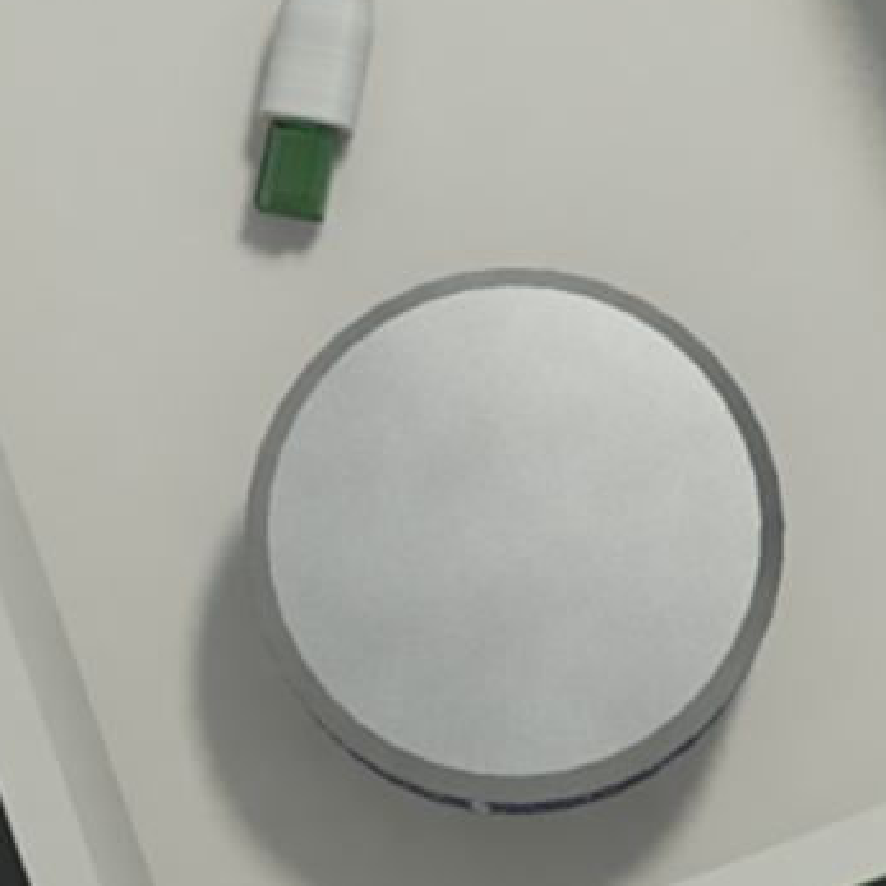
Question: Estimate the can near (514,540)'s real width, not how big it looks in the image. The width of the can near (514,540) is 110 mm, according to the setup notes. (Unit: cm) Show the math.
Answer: Real size = 11.0 cm (as stated)
There's nothing to calculate: the width is 11.0 cm.
